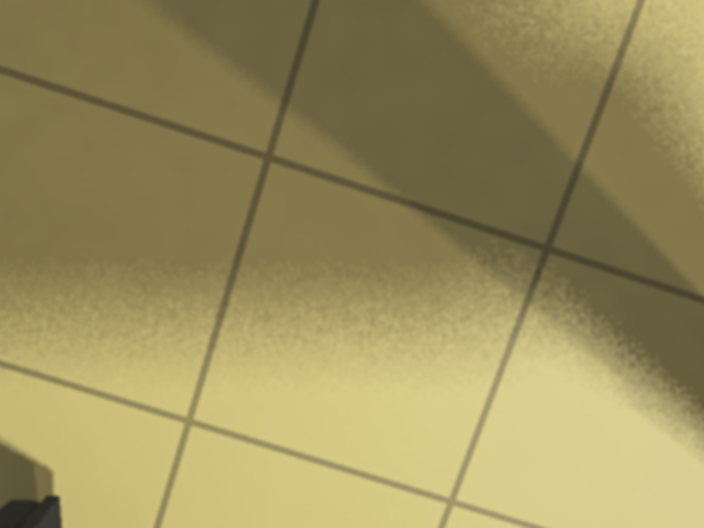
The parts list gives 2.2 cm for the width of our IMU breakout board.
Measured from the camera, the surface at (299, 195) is 10.6 cm away.
